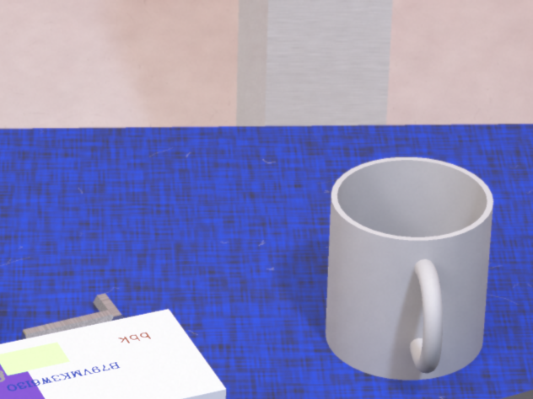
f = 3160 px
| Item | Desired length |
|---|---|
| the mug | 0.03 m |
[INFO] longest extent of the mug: 0.12 m
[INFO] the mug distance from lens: 1.59 m
